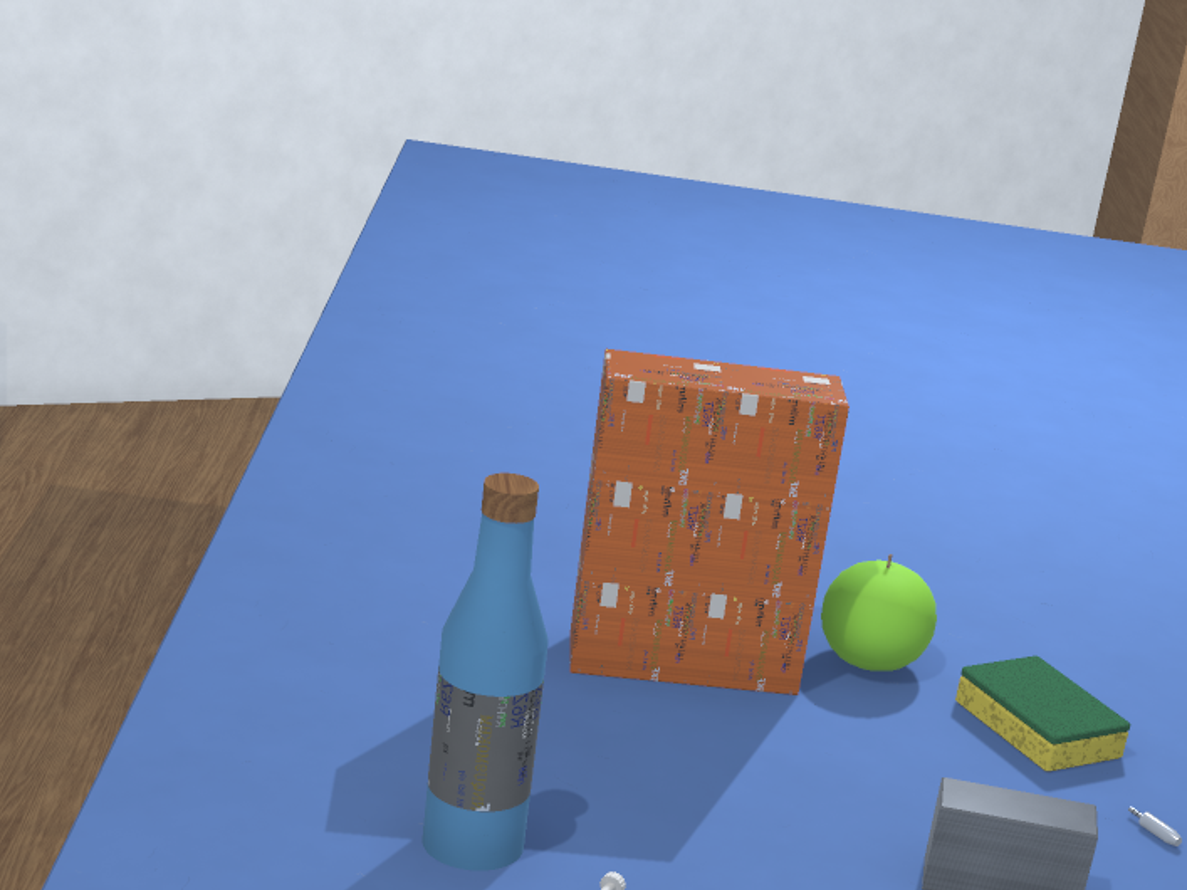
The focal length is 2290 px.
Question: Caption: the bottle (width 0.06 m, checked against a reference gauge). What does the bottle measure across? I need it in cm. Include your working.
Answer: True size ≈ 6.0 cm (as stated)
No estimate is needed, so the answer is 6.0 cm.
